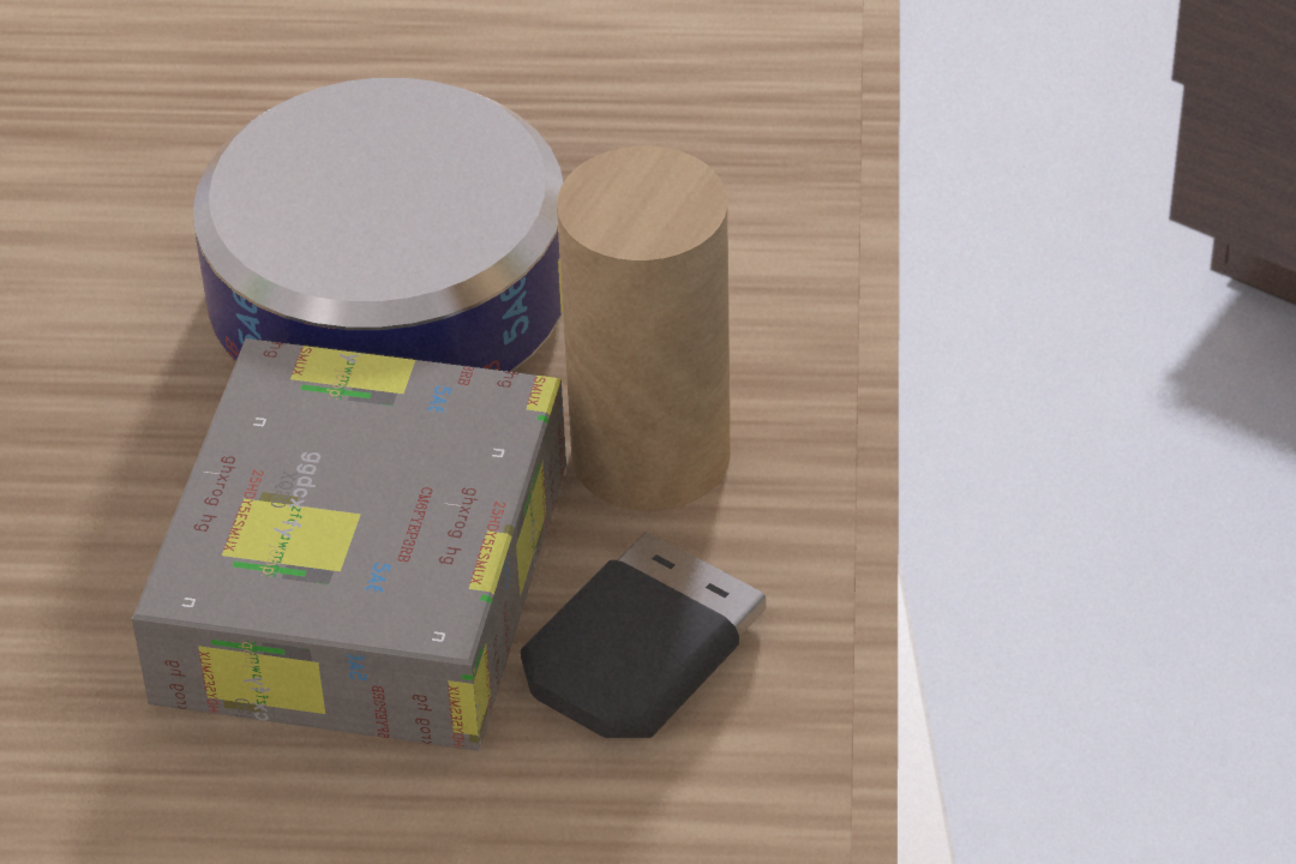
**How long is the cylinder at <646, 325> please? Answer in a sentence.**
The longest visible dimension of the cylinder at <646, 325> is 0.084 meters.

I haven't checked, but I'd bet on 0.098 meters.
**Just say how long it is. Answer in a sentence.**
The true length of the cylinder at <646, 325>, not its pixel size, is 0.084 meters.

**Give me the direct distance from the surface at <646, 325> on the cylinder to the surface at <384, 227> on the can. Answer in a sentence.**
The Euclidean distance from the surface at <646, 325> on the cylinder to the surface at <384, 227> on the can measures 0.085 meters.

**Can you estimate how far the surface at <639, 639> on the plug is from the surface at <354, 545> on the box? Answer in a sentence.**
The distance from the surface at <354, 545> on the box to the surface at <639, 639> on the plug is 0.063 meters.

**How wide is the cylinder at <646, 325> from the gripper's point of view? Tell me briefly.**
The true width of the cylinder at <646, 325> is 0.035 meters.

